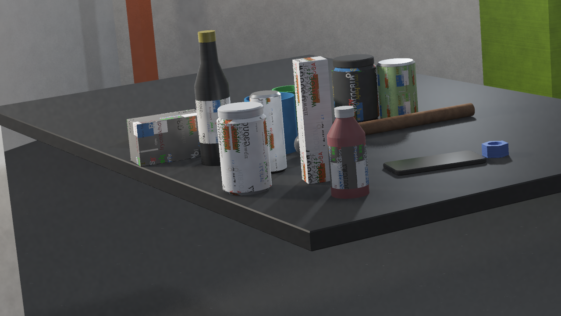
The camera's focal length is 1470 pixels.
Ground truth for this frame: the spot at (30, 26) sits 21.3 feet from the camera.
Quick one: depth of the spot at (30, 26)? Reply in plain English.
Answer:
It's 21.3 feet away.
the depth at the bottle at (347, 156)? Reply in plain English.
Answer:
That's 7.4 feet.
